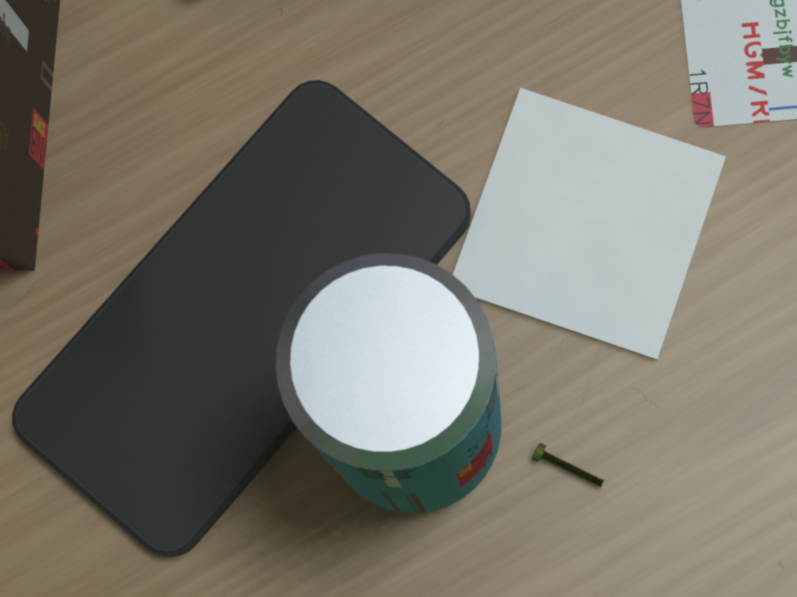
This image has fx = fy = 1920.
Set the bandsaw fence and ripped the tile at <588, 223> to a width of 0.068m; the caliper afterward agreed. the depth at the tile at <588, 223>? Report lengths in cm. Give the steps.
True size = 6.8 cm (given)
Opposite edges: (484, 188), (690, 258)
Size in pixels = √((690 - 484)² + (258 - 188)²) = 218 px
Depth = focal length × true size / size in pixels = 1920 × 6.8 / 218 = 59.9 cm
